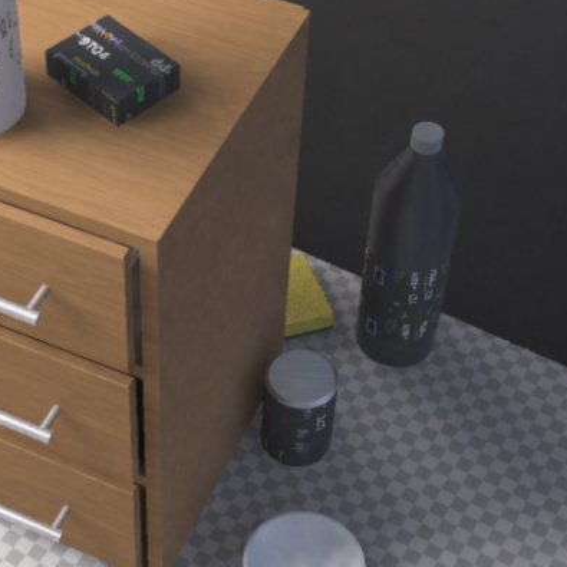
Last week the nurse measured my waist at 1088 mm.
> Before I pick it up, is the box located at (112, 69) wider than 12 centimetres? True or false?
False
